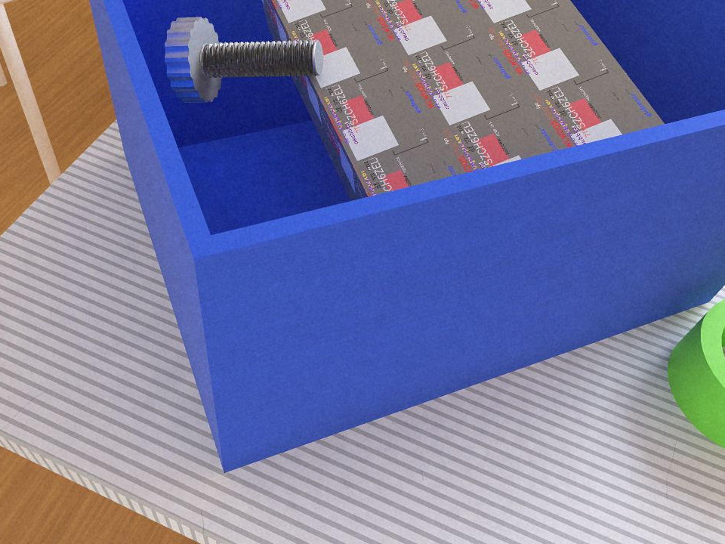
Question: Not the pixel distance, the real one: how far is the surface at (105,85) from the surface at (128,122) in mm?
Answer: 1407 millimeters

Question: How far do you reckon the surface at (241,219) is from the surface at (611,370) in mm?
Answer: 306 millimeters

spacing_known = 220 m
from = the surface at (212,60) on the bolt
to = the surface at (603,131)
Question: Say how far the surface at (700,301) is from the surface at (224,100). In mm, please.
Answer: 418 millimeters

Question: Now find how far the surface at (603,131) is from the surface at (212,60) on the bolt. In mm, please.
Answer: That 220 m doesn't fit this picture. I'd estimate 220 millimeters.

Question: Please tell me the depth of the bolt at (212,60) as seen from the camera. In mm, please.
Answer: 386 millimeters

